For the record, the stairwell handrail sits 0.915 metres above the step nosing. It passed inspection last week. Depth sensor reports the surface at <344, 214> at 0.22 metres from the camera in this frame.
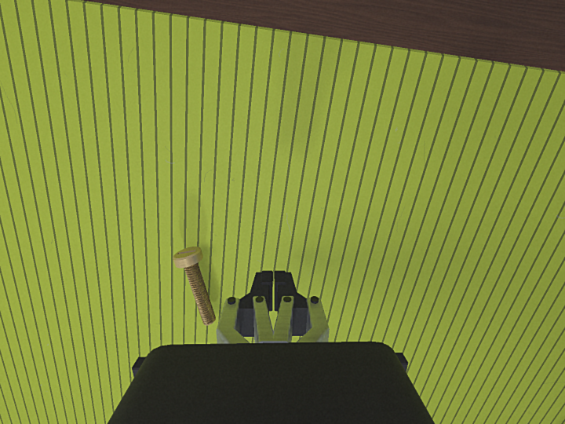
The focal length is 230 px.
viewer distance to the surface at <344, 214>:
0.22 metres.
